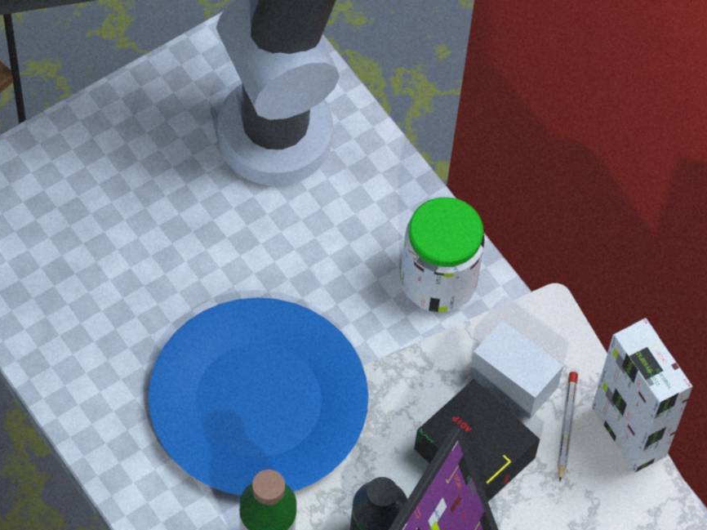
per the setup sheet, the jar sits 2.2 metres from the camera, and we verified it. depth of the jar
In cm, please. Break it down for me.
Depth ≈ 220.0 cm (from the question)
So the depth is 220.0 cm.
